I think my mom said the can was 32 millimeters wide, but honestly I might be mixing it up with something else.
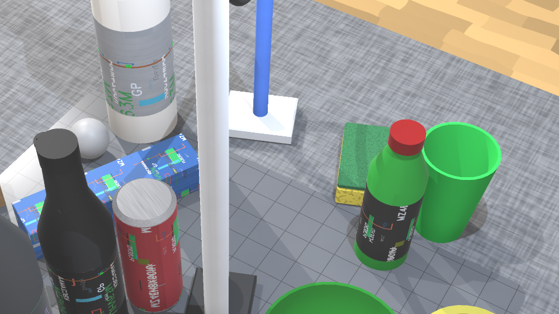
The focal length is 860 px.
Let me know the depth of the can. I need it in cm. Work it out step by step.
Physical size ~ 5.1 cm
Endpoints: (119, 247), (179, 243)
Size in the image = sqrt((179 - 119)**2 + (247 - 243)**2) = 60 px
Distance = focal length * physical size / size in the image = 860 * 5.1 / 60 = 73.1 cm
